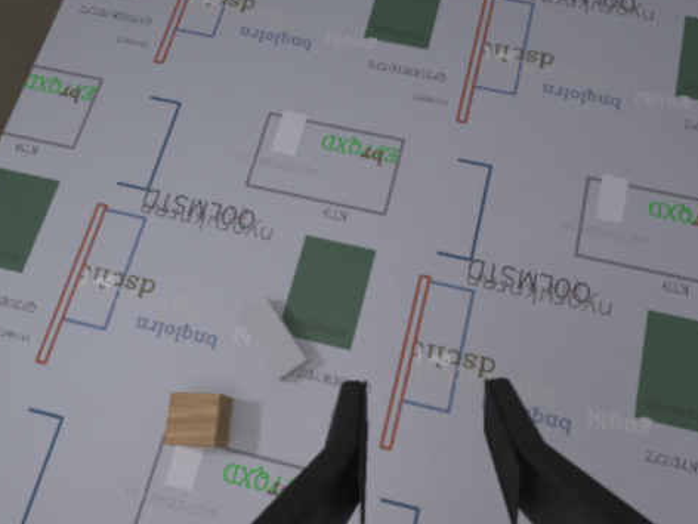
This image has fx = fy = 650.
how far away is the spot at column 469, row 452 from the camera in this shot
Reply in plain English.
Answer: 47 cm or so.
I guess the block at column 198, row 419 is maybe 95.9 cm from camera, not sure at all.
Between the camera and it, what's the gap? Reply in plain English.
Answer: 46 cm, roughly.
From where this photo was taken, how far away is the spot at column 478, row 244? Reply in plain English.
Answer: I'd say 51.7 cm.
